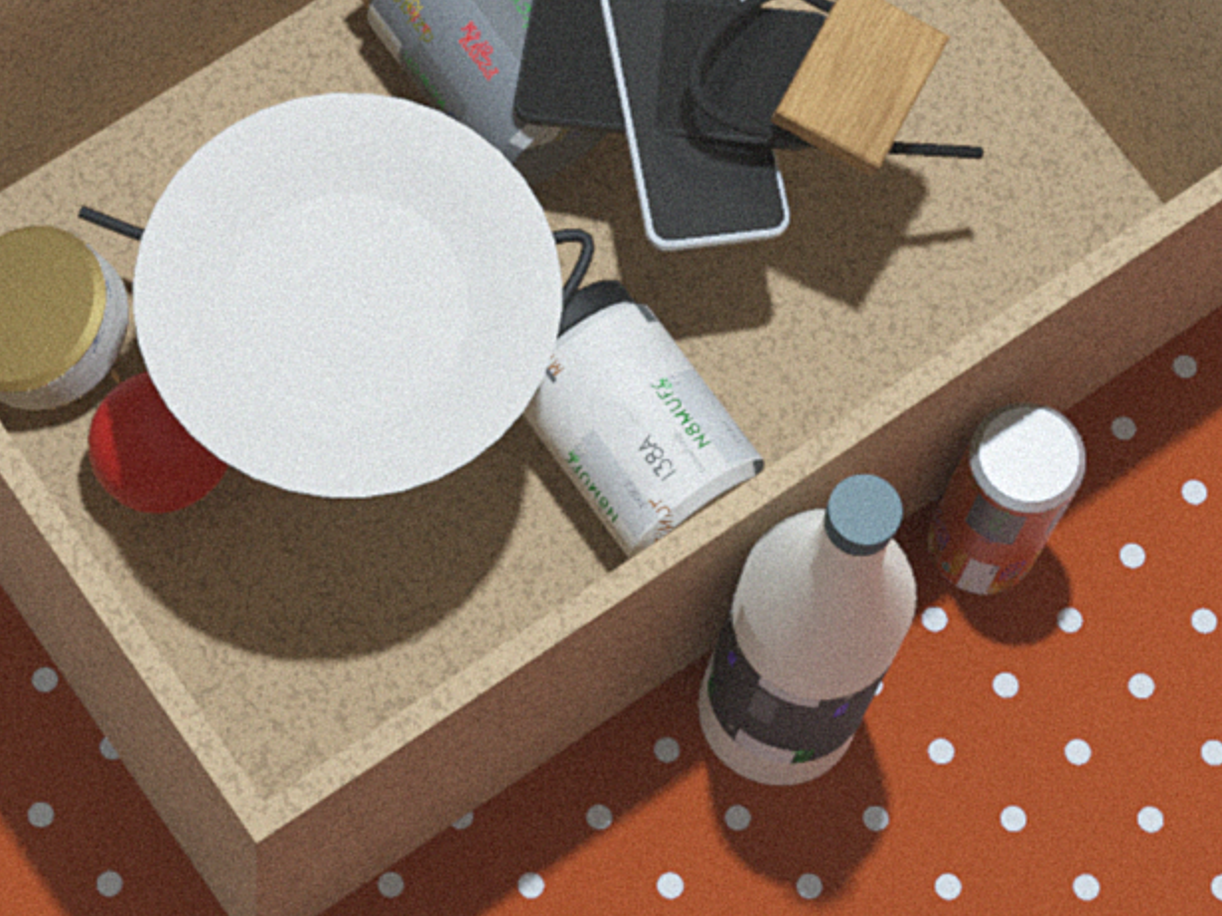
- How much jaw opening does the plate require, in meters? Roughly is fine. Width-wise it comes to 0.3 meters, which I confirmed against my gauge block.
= 0.3
